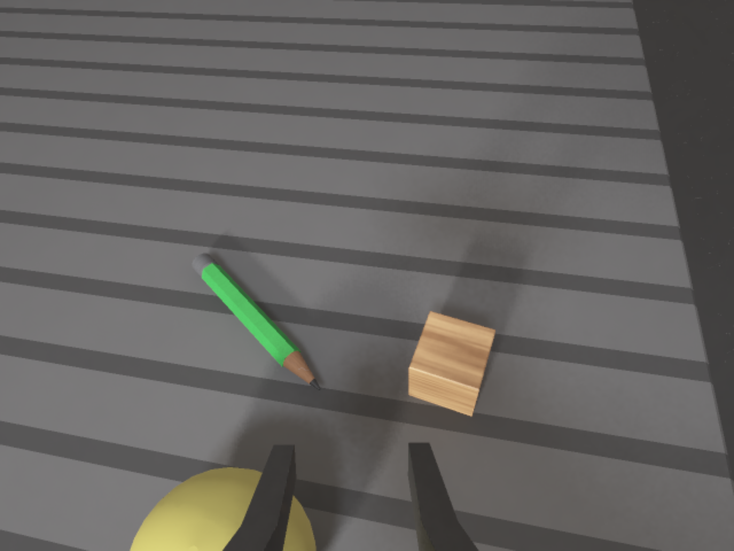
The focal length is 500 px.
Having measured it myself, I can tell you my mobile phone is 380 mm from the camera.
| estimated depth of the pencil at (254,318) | 230 mm. |
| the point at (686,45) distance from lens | 1555 mm. |
